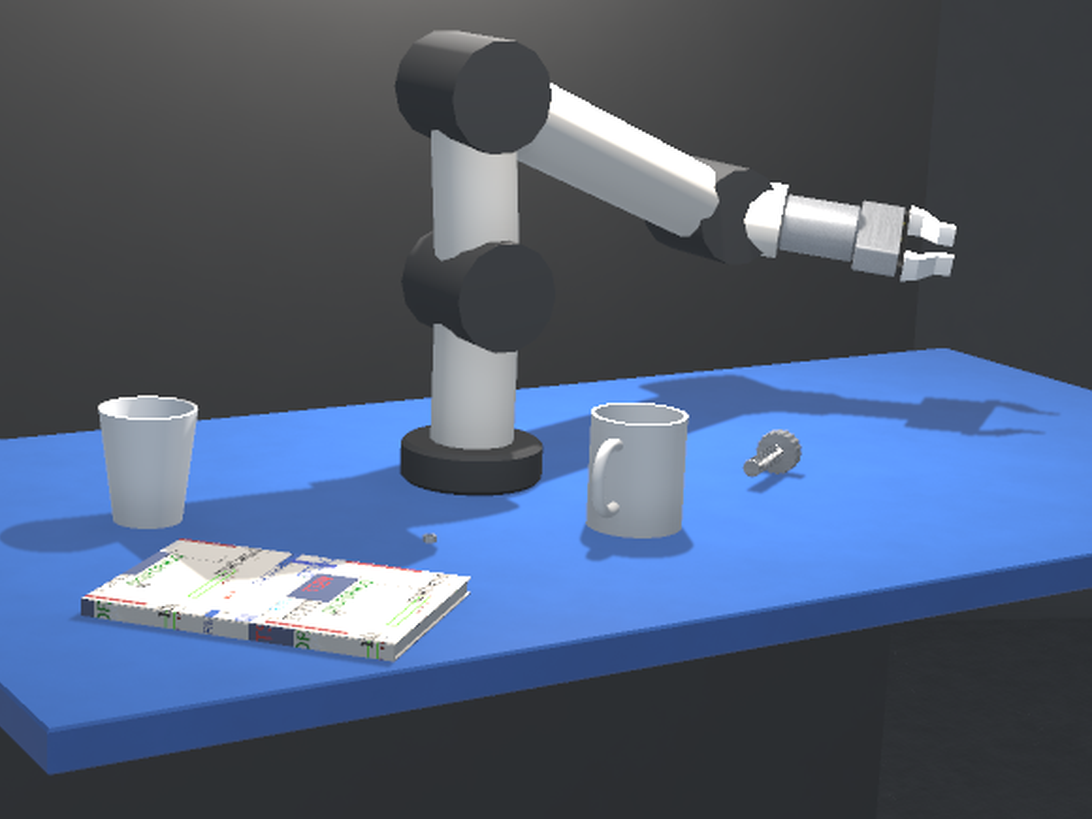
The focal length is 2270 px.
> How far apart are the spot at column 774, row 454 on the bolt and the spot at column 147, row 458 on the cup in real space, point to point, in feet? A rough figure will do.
2ft.
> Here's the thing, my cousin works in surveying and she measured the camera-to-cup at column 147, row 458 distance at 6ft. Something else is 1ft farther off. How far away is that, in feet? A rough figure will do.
7ft.
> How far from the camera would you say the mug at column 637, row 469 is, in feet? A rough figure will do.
6ft.
